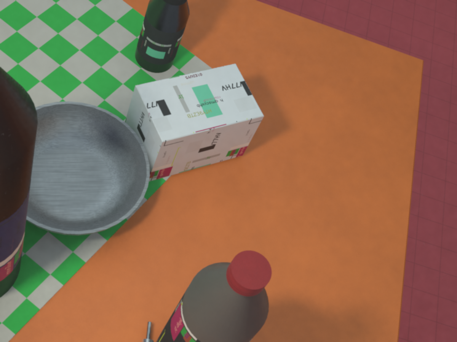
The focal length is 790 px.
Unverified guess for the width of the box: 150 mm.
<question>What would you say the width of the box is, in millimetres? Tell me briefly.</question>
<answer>Something like 123 mm.</answer>
